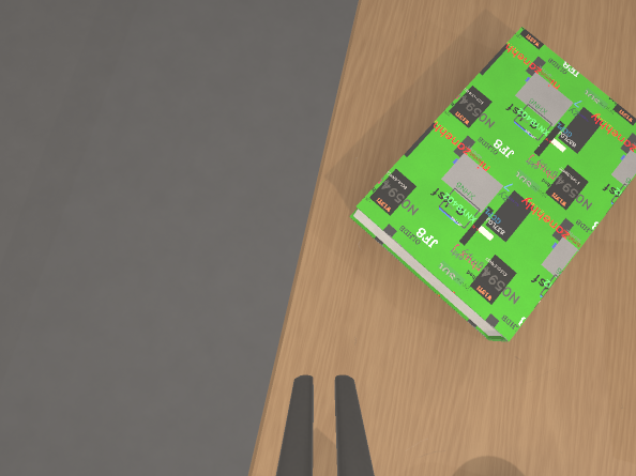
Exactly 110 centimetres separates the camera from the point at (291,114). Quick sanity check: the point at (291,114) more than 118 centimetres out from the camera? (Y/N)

N.

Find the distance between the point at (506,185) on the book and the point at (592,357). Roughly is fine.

Roughly 13 centimetres.

